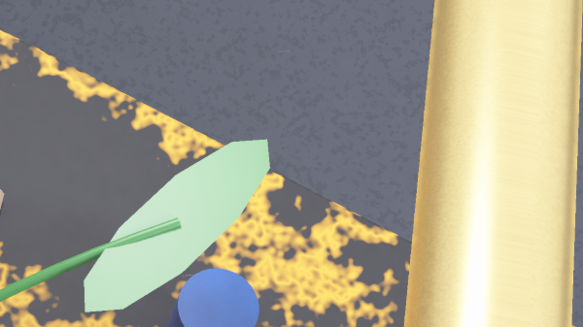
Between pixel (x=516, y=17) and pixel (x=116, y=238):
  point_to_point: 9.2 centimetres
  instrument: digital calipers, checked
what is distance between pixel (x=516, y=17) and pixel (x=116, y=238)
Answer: 9.2 centimetres
